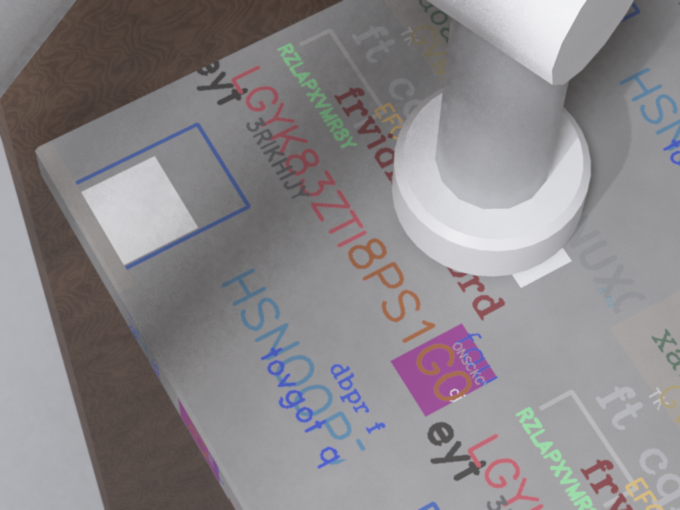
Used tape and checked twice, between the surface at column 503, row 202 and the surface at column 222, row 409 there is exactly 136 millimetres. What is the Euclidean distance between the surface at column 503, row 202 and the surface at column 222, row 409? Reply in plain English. The direct distance between the surface at column 503, row 202 and the surface at column 222, row 409 works out to 136 millimetres.
